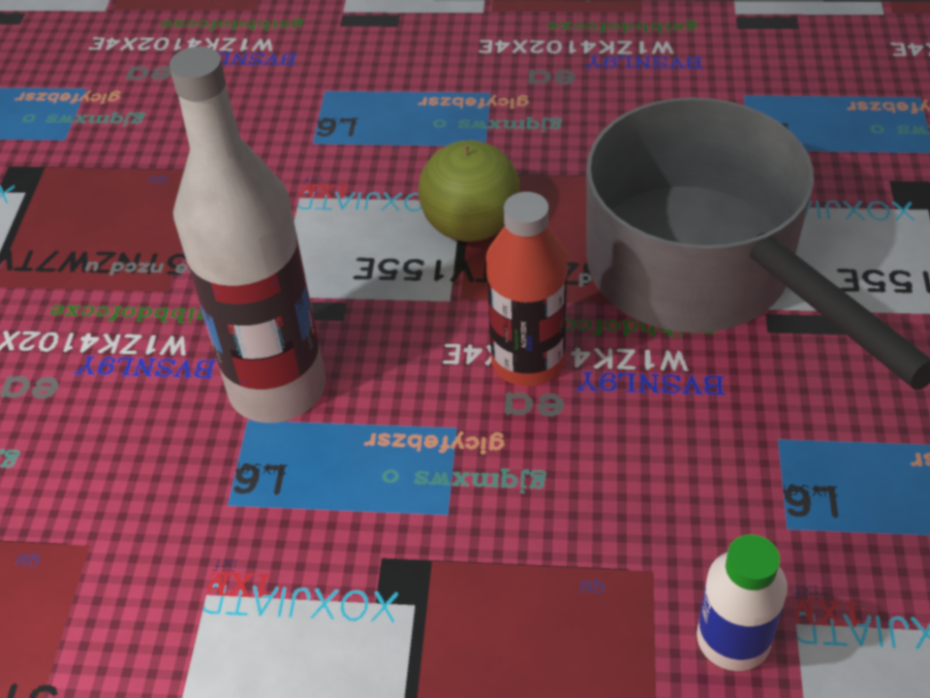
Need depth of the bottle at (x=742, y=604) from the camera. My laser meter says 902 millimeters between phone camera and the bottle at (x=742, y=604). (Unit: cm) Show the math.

Distance = 90.2 cm, as given
Answer: 90.2 cm
